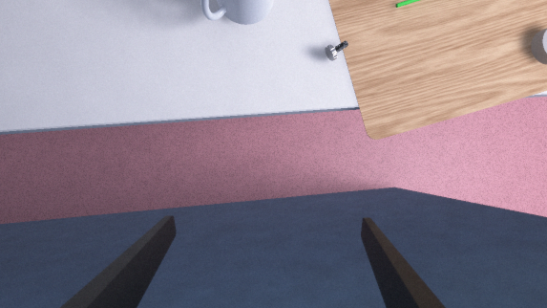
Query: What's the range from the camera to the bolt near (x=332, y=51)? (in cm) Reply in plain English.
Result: The z-distance from the camera to the bolt near (x=332, y=51) is 40.4 centimeters.
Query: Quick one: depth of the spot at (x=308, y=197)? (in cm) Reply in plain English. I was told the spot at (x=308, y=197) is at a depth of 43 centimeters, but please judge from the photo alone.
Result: Relative to the camera, the spot at (x=308, y=197) sits at a depth of 109.4 centimeters.
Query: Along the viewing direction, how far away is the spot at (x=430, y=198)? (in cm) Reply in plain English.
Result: The camera depth at the spot at (x=430, y=198) is 85.6 centimeters.
